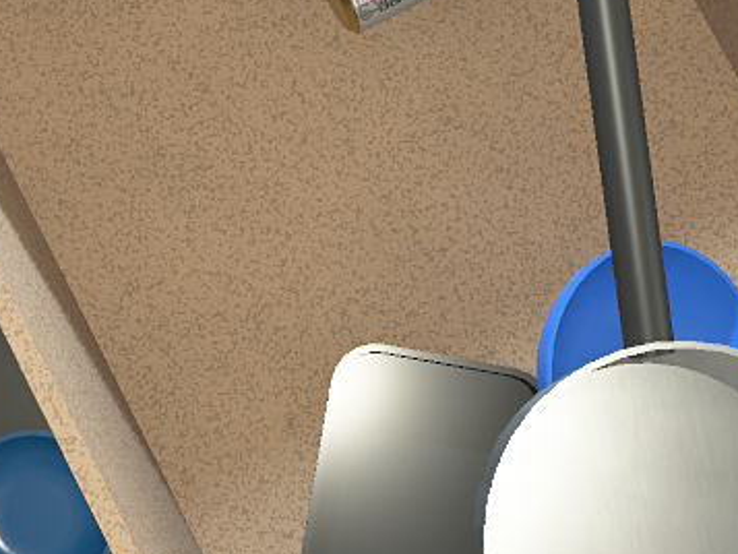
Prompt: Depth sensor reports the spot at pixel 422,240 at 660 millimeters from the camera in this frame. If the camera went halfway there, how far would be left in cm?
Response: 33 cm

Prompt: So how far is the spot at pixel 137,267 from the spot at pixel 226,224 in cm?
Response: 4.1 cm

